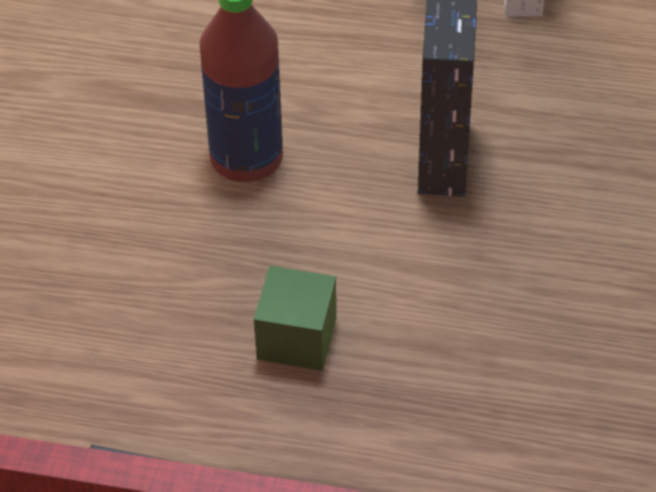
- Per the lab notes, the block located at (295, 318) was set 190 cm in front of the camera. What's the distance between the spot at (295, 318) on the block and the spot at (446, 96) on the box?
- 28 cm
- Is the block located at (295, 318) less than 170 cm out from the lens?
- no
